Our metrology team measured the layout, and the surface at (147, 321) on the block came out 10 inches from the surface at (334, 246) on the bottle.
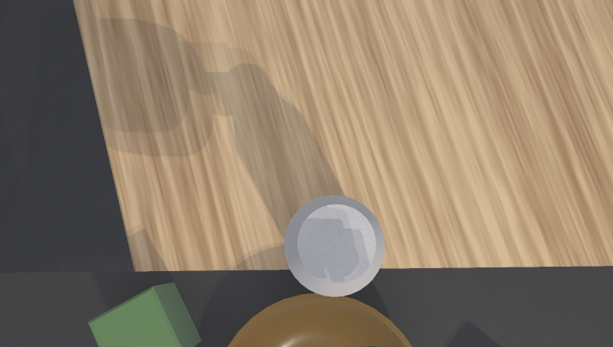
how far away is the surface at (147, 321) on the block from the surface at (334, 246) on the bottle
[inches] I'll go with the given 10 inches.
